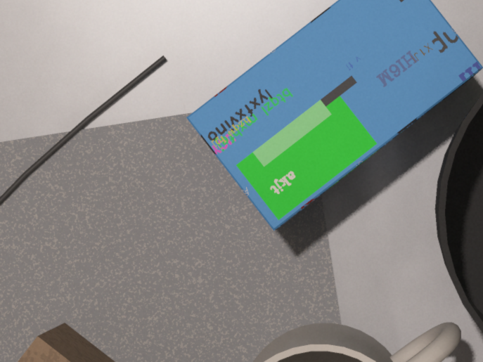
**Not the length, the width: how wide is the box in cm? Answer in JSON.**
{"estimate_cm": 6.8}

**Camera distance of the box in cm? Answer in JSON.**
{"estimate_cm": 81.5}

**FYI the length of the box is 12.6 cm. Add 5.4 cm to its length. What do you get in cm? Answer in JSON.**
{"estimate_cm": 18}

